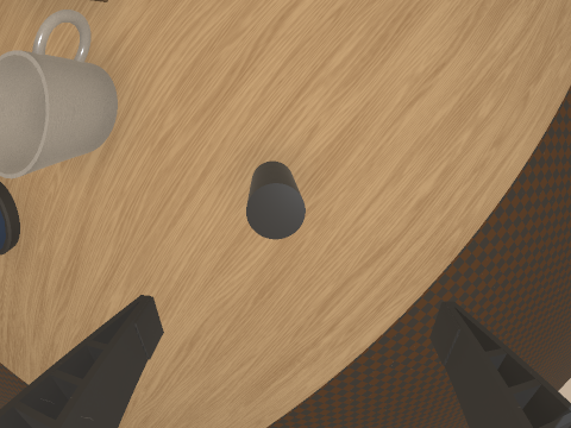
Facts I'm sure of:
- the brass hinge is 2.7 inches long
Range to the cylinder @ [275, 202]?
About 7 inches from the camera.

